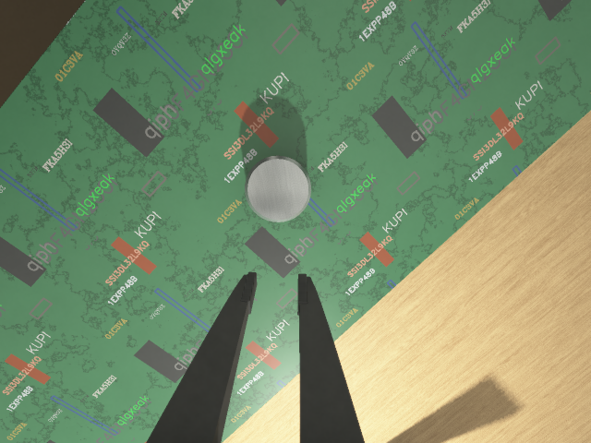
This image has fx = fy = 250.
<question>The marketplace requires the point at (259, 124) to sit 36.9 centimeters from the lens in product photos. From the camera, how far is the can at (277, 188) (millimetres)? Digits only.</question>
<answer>313</answer>
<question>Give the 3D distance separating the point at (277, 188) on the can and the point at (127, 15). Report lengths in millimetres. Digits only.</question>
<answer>264</answer>
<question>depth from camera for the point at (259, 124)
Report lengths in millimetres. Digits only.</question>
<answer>327</answer>
